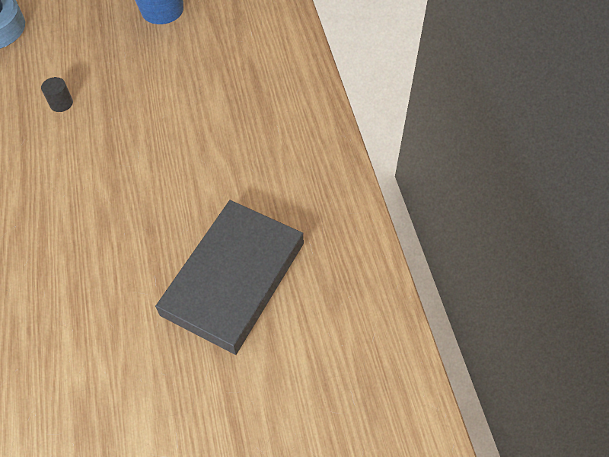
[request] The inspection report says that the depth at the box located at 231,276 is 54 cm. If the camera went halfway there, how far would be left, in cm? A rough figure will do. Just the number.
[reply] 27
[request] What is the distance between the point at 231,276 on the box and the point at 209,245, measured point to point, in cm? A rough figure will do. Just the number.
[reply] 3
